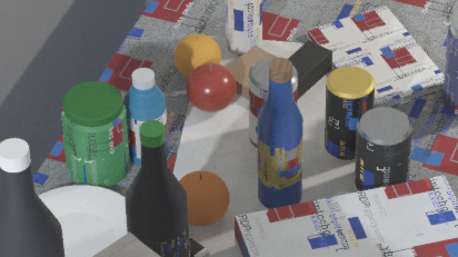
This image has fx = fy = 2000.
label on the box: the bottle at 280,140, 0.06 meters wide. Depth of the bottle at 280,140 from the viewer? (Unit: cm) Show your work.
True size = 6.0 cm (given)
Endpoints: (258, 133), (302, 133)
Size in pixels = 302 - 258 = 44 px
Depth = focal length × true size / size in pixels = 2000 × 6.0 / 44 = 272.7 cm
